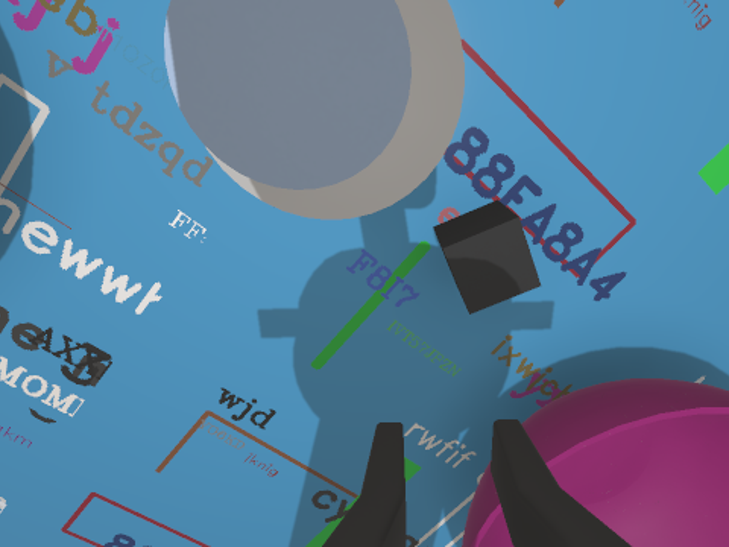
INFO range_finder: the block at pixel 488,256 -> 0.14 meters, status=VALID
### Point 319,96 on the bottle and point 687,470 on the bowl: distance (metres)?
0.243 meters

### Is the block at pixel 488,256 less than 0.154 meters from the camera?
yep

